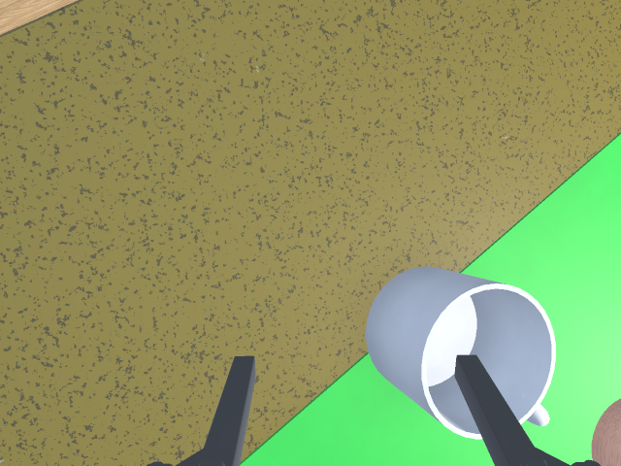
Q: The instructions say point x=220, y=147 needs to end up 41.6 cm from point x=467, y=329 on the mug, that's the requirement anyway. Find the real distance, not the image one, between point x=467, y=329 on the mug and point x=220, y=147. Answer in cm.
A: 21.5 cm.
